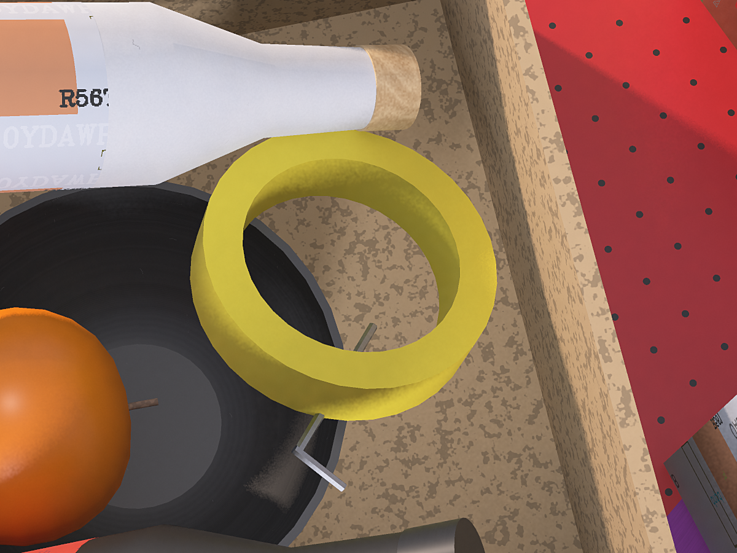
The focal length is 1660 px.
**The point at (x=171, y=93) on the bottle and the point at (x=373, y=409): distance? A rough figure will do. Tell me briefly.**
Somewhere around 12 cm.

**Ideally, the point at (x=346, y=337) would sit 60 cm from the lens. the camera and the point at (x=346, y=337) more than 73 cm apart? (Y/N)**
N

